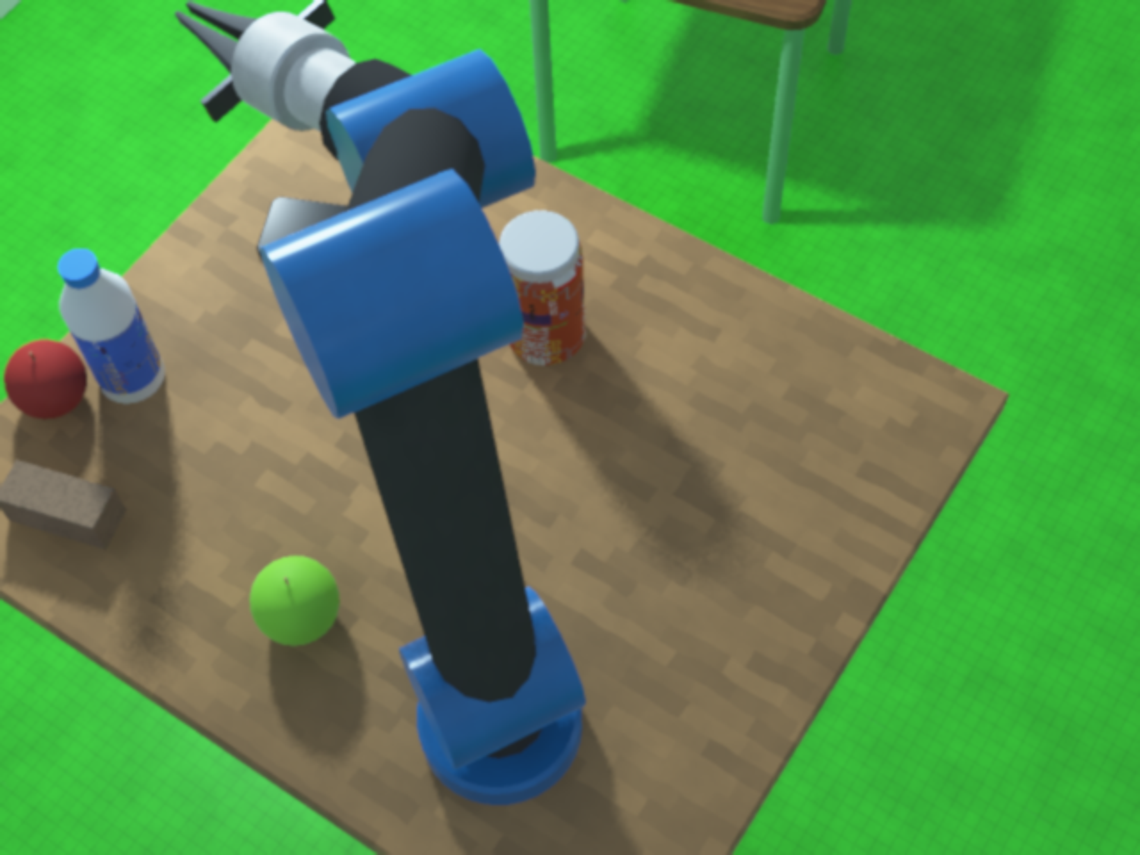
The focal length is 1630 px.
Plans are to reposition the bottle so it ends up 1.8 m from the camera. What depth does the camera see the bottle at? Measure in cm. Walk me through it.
True size ≈ 5.8 cm
Edges: (74, 341), (138, 309)
Apparent size = √((138 - 74)² + (341 - 309)²) = 72 px
Distance = focal length × true size / apparent size = 1630 × 5.8 / 72 = 131.3 cm
